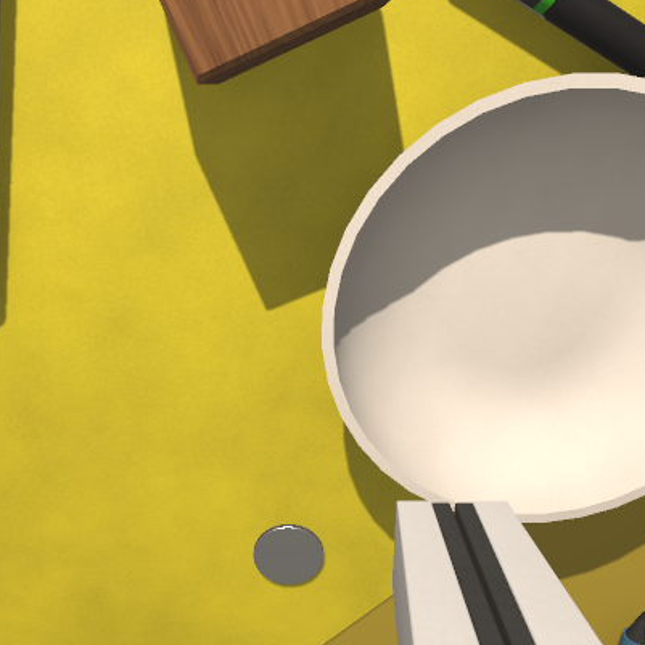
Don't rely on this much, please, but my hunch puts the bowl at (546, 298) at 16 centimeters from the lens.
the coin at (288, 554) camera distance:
22.8 centimeters
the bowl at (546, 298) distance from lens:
19.8 centimeters
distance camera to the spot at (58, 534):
22.5 centimeters
